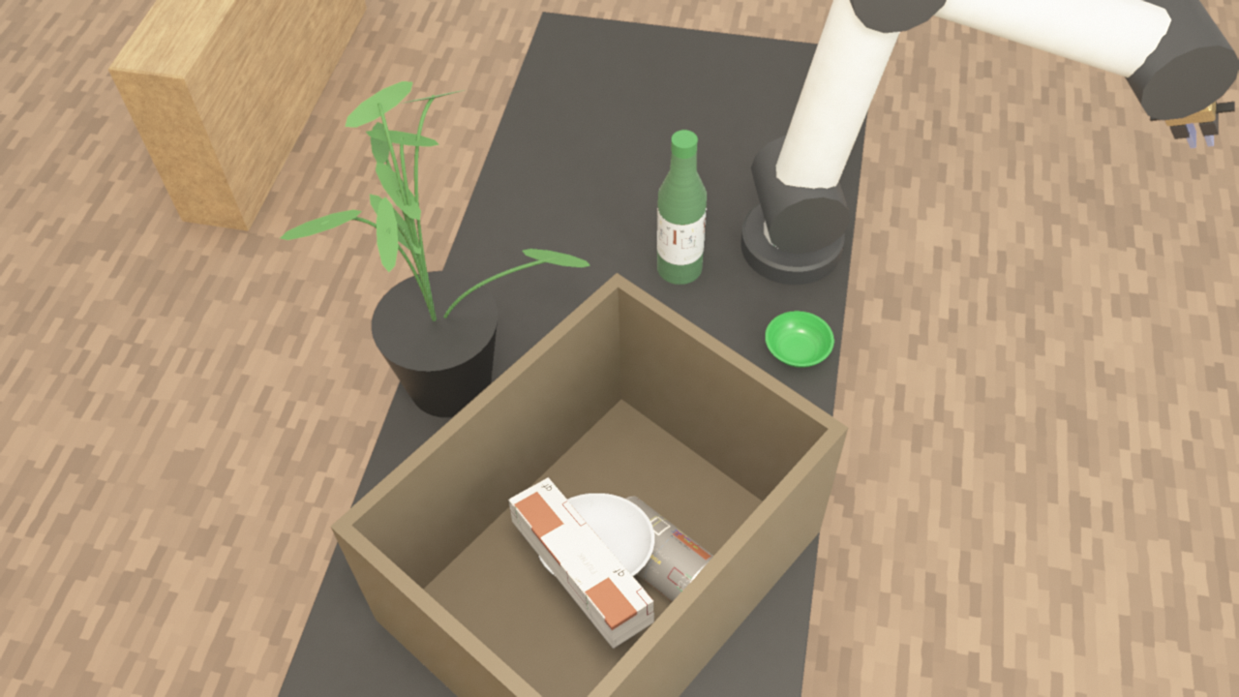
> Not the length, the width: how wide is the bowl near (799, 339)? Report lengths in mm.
83
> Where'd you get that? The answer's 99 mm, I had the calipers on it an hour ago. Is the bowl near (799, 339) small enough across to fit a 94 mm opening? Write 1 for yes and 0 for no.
0
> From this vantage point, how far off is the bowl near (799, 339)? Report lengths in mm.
1705
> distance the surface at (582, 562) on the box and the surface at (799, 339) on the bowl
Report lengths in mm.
567
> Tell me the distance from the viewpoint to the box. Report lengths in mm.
1312
